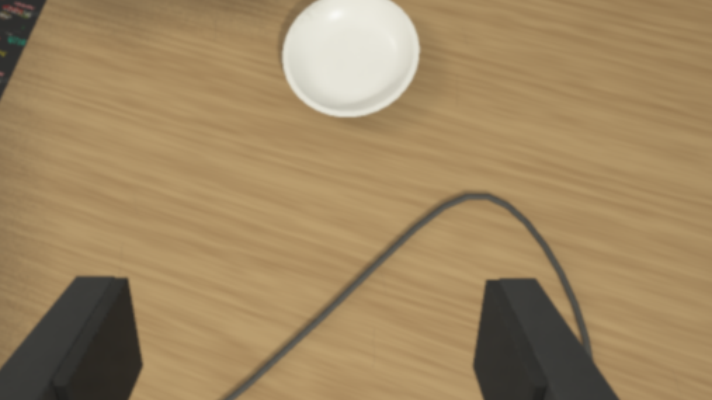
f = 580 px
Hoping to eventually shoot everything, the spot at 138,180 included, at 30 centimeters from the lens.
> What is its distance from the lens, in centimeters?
34.3 centimeters
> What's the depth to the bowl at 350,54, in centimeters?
34.7 centimeters
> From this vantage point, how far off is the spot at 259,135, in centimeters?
34.4 centimeters
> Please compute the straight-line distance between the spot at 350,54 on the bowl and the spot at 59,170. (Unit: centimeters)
18.9 centimeters
